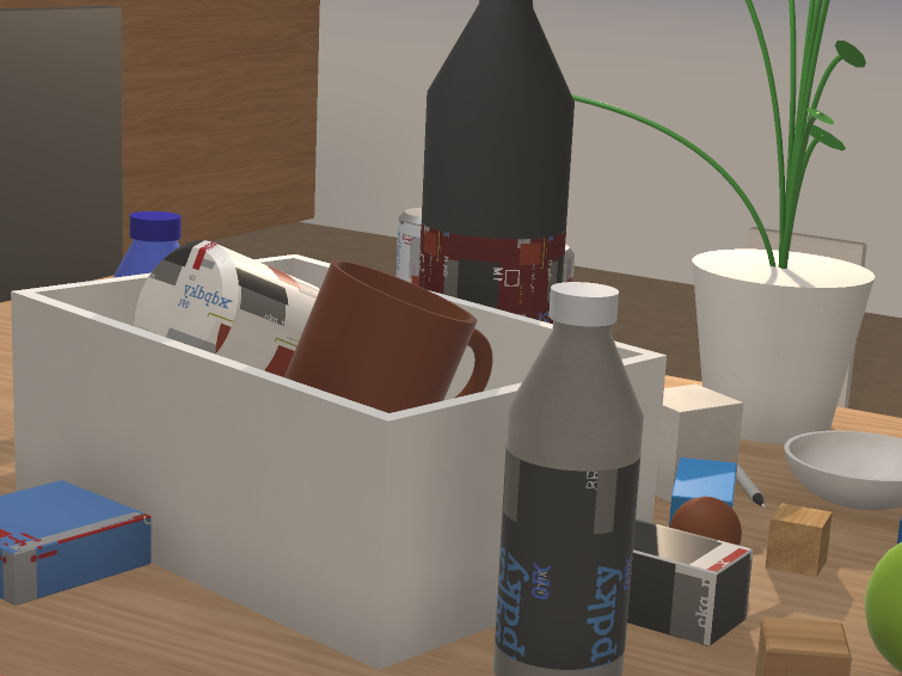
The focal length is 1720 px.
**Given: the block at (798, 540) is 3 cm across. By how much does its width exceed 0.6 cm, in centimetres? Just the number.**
2.4

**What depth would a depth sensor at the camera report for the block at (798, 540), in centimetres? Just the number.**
86.5

